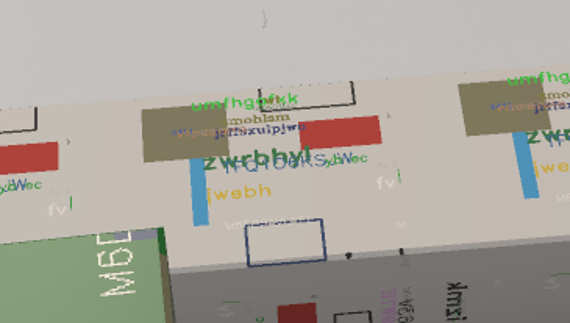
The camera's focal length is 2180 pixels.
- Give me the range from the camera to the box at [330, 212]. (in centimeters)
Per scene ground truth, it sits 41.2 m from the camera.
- I think there's been a mix-up: it looks like 41.2 cm, not 41.2 m.
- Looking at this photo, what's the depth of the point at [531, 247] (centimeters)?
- Close to 40.7 cm.
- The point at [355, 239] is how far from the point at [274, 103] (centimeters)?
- That's roughly 3.8 cm.
